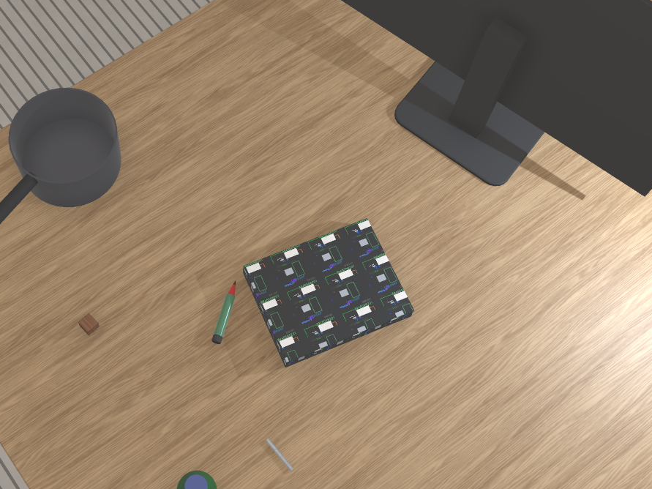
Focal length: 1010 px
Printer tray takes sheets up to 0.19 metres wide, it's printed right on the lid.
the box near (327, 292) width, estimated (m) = 0.22
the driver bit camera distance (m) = 1.46
